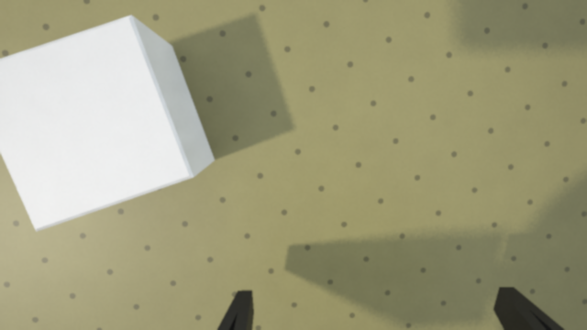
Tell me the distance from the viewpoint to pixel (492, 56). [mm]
Somewhere near 116 mm.
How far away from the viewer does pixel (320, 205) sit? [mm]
Depth: 117 mm.
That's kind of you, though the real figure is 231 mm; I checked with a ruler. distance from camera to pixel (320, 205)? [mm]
231 mm.
